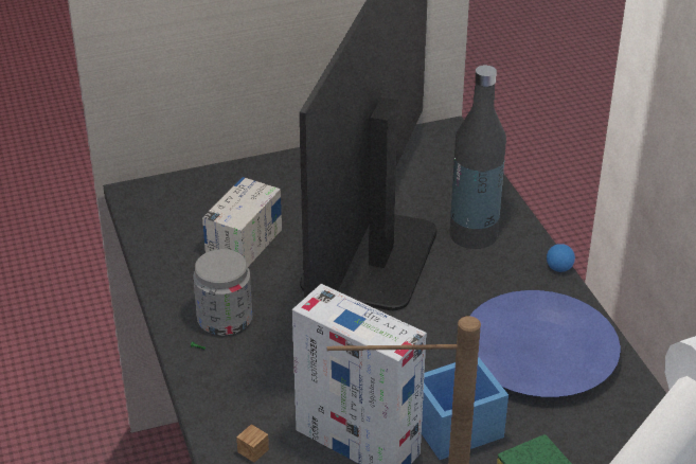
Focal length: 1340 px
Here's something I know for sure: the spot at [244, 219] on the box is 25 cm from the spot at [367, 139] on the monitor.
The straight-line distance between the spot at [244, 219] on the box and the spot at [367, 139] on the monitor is 25 cm.
